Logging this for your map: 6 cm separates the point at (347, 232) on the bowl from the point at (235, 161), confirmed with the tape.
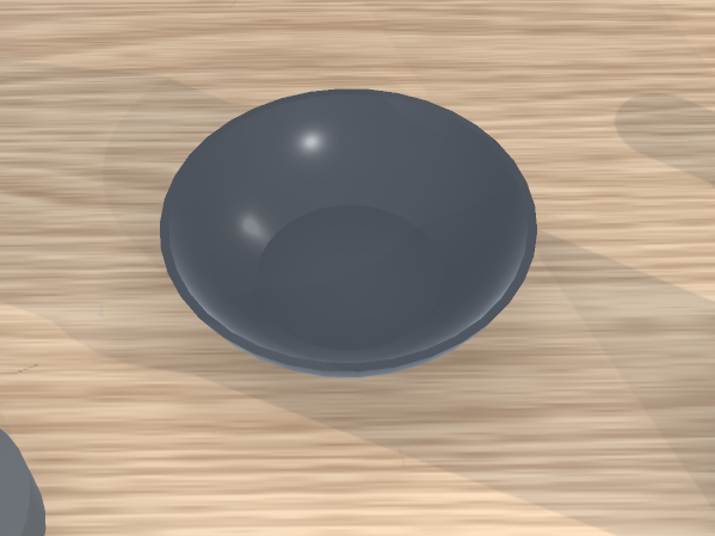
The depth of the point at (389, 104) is 49 cm.
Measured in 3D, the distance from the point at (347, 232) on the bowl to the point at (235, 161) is 6 cm.
